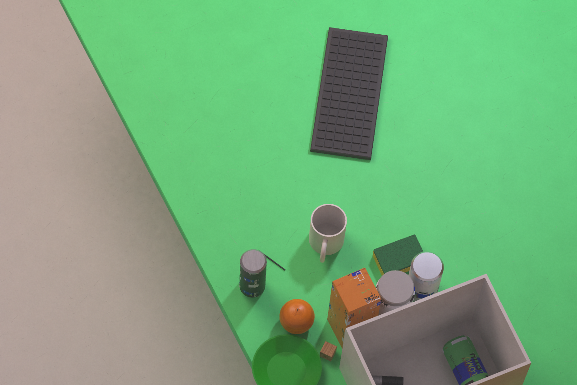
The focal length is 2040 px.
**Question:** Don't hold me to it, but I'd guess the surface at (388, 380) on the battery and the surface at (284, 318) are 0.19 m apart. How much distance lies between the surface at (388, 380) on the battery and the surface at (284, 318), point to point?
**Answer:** Approx. 0.24 m.

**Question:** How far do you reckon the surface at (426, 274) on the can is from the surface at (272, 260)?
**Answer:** Approx. 0.34 m.

